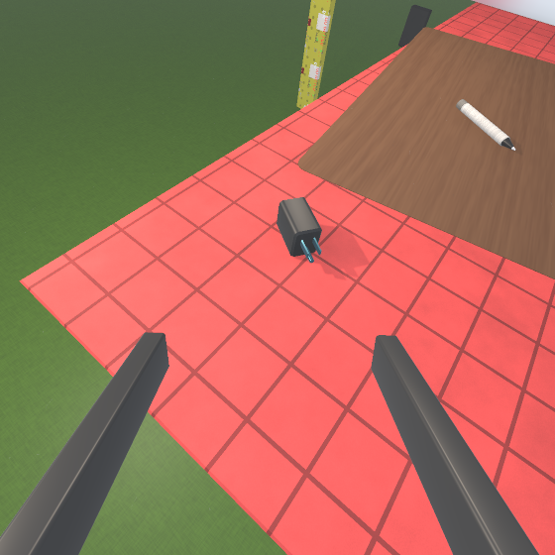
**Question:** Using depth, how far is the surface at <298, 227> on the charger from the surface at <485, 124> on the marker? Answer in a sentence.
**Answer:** Measured in 3D, the distance from the surface at <298, 227> on the charger to the surface at <485, 124> on the marker is 40.1 cm.

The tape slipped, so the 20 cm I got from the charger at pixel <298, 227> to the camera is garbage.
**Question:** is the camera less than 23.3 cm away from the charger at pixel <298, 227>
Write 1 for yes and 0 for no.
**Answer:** 0

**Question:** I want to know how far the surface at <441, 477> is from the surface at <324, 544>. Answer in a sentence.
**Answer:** The vector from the surface at <441, 477> to the surface at <324, 544> has a length of 18 cm.

